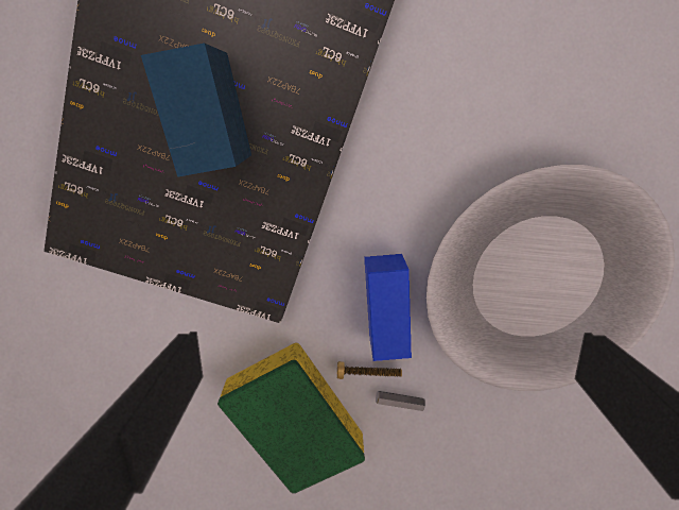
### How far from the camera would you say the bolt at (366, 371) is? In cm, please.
28.6 cm

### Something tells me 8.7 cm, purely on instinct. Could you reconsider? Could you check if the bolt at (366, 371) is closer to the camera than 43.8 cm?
yes

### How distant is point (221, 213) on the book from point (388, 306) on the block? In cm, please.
10.8 cm

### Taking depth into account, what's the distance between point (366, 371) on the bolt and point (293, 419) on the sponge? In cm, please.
5.6 cm

